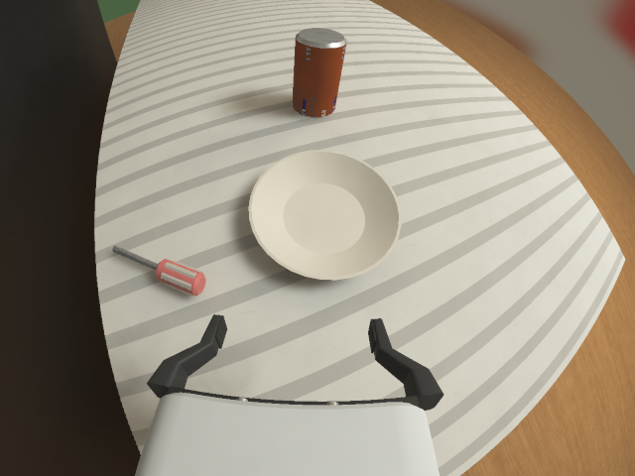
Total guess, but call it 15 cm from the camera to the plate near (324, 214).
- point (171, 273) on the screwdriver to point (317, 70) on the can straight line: 28.8 cm
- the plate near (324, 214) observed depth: 30.3 cm
